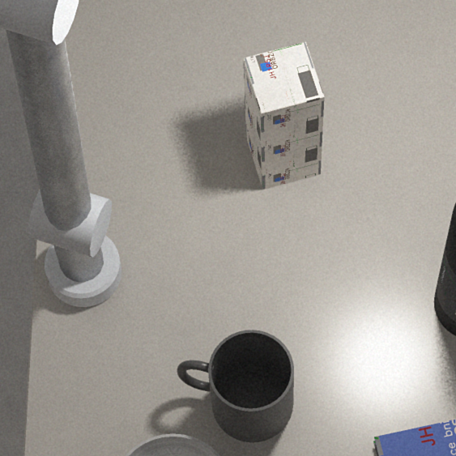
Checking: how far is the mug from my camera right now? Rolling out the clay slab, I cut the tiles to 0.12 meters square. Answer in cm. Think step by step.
Actual span: about 10.5 cm
Endpoints: (213, 412), (287, 350)
Span in the image = sqrt((287 - 213)^2 + (412 - 350)^2) = 97 px
Focal length: about 1870 px
Distance from the camera = focal length * actual span / span in the image = 1870 * 10.5 / 97 = 202.4 cm
